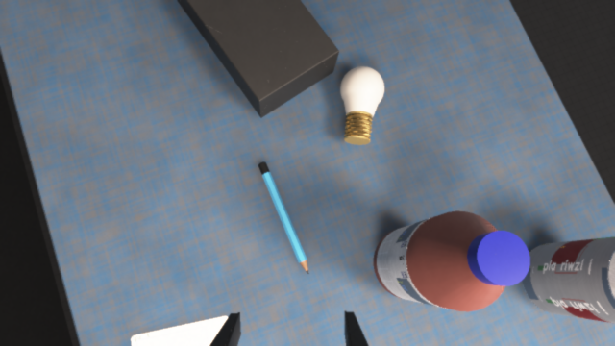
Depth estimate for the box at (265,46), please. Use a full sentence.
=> Relative to the camera, the box at (265,46) sits at a depth of 0.408 m.
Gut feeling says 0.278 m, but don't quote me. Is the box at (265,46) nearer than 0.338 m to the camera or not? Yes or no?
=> no
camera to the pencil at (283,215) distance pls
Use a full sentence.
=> Relative to the camera, the pencil at (283,215) sits at a depth of 0.414 m.
